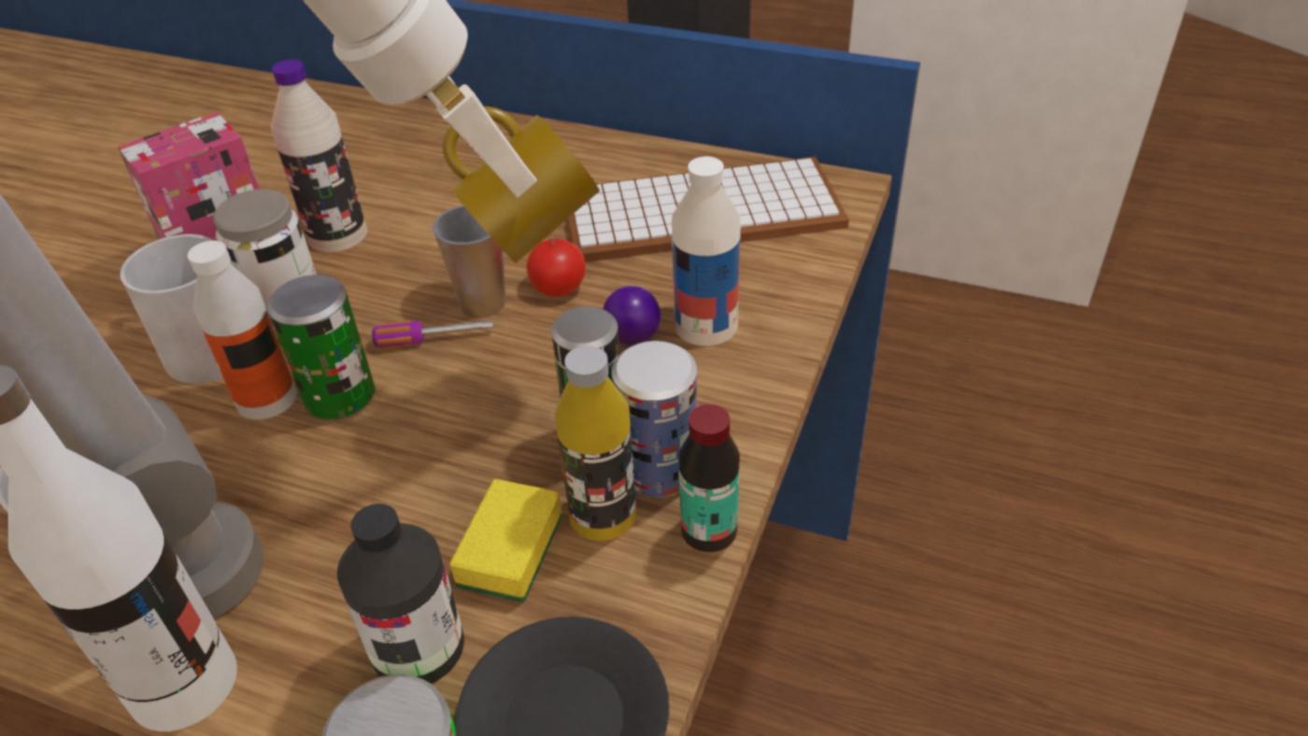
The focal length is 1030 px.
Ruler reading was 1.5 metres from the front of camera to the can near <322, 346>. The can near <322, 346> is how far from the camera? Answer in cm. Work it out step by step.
Distance from the camera ≈ 150.0 cm (from the question)
So the depth is 150.0 cm.
